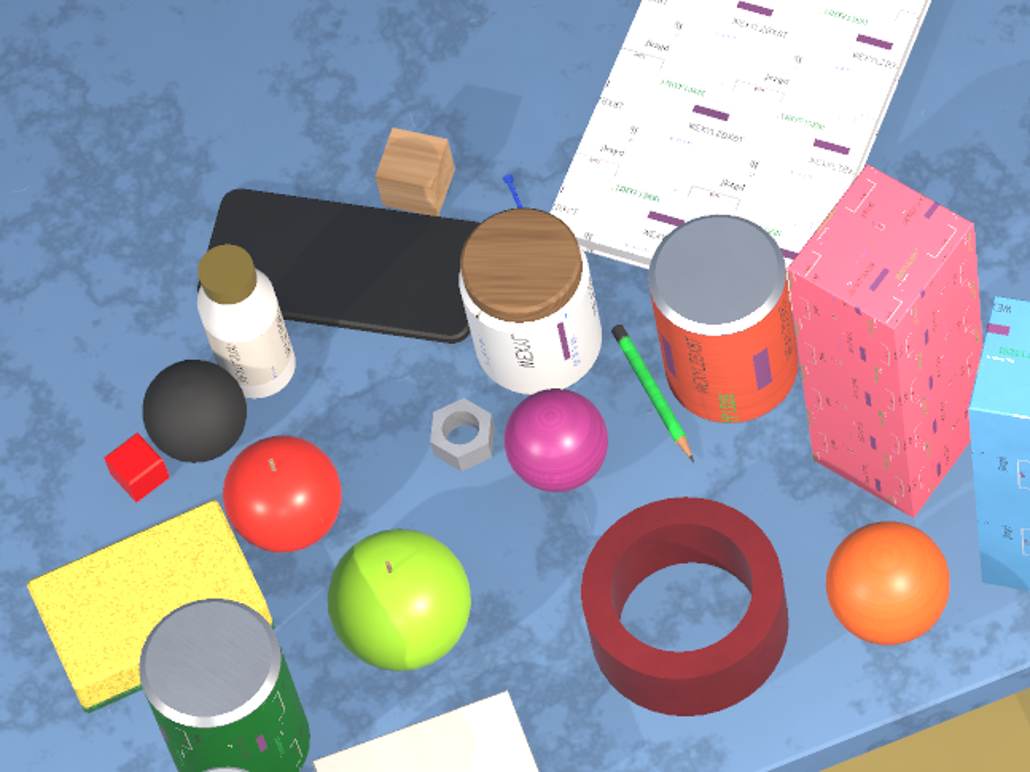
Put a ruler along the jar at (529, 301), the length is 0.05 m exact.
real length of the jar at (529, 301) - 0.05 m
